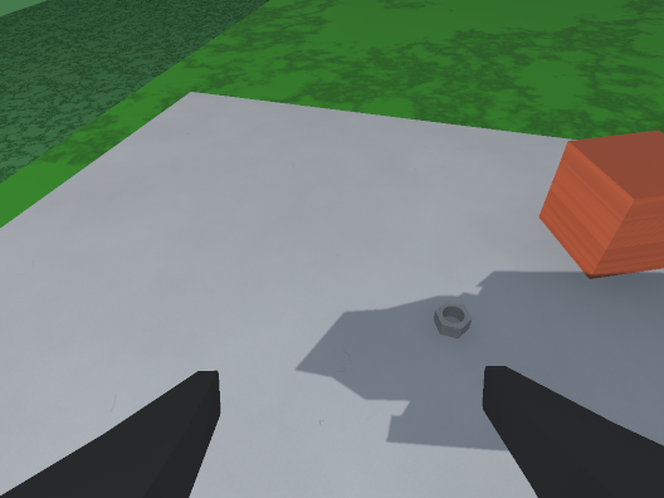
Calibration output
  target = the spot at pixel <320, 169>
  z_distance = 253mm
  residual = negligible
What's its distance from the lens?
253mm
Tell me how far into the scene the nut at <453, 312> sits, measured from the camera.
169mm
